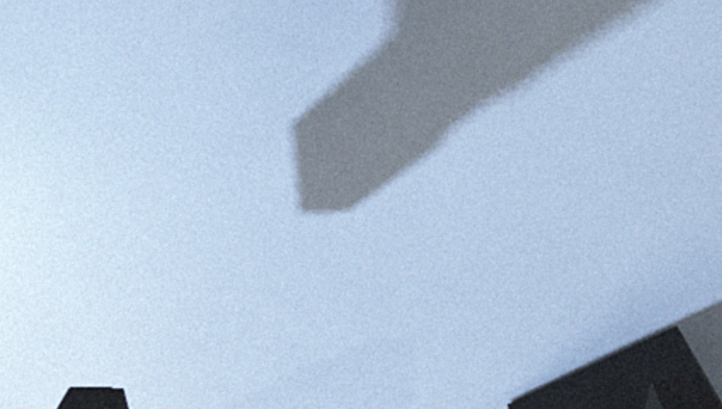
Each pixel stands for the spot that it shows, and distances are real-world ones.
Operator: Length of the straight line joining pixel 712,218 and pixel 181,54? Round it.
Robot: About 12 cm
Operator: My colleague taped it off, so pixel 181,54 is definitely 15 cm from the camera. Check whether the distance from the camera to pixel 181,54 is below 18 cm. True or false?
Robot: True
